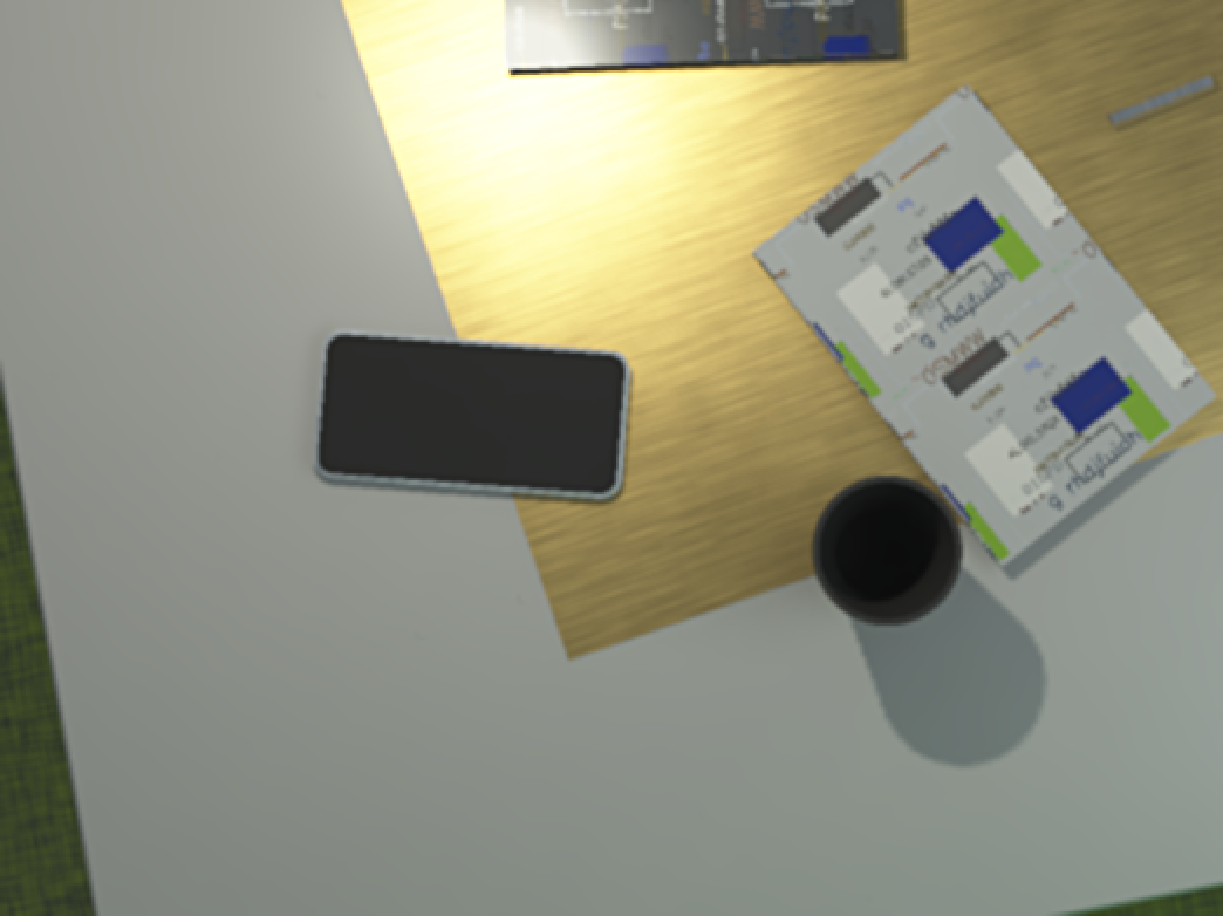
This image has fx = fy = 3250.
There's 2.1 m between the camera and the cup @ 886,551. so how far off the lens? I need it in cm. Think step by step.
Distance from the camera = 210.0 cm, as given
There's nothing to calculate: the depth is 210.0 cm.
